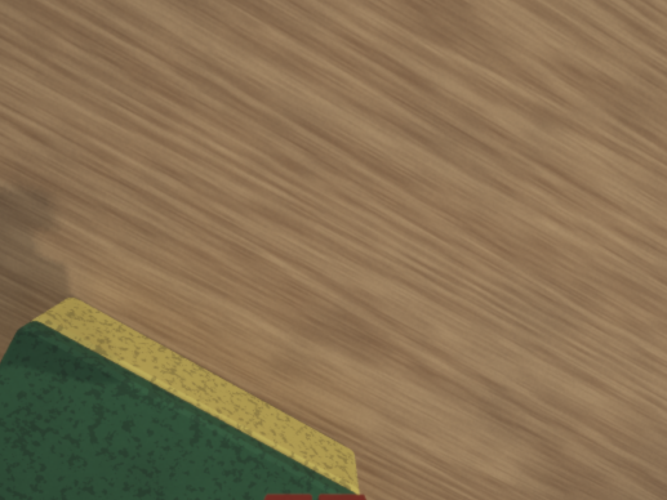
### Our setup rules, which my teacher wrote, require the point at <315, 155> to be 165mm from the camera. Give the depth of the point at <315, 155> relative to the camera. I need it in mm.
162

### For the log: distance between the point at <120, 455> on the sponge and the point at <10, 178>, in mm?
83

